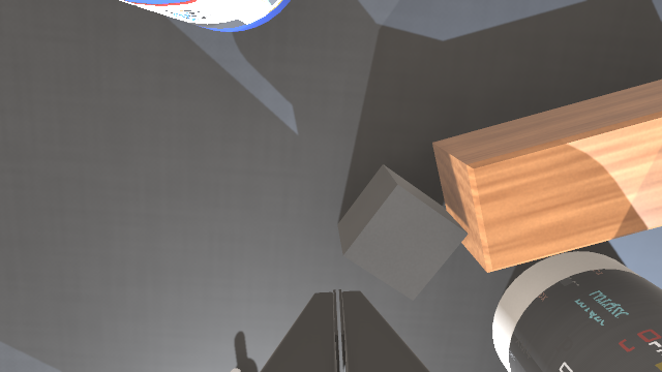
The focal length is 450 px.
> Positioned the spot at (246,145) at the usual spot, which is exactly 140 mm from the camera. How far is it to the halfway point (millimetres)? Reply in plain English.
Going by the figure you gave, it's 70 mm.
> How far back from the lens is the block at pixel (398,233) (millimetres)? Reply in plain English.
That's 123 mm.
